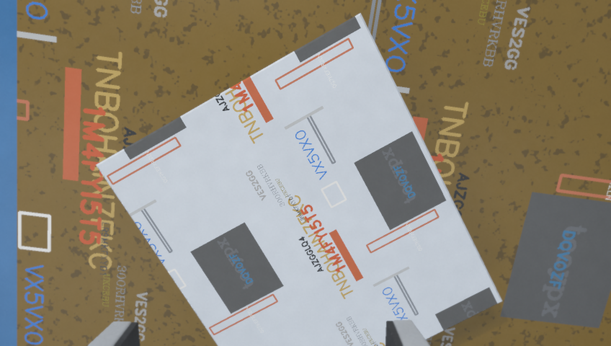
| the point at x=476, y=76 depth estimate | 0.191 m |
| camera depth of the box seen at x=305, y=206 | 0.176 m |
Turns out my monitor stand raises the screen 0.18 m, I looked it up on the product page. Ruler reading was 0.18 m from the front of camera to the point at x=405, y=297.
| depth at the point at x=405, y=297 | 0.18 m |
